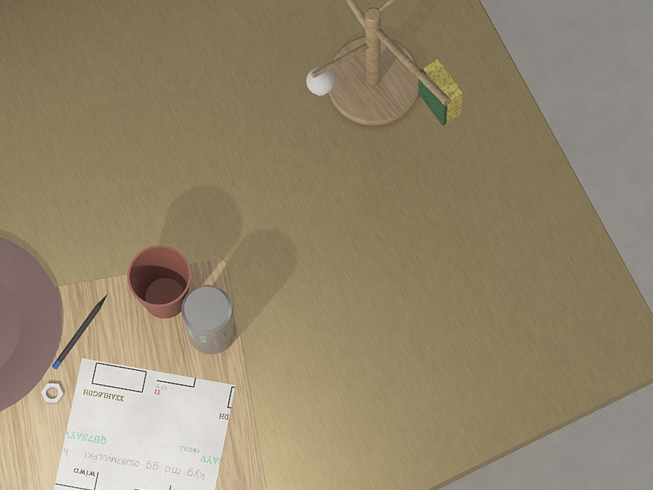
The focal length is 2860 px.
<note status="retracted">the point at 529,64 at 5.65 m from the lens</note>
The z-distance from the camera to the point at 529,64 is 4.69 m.
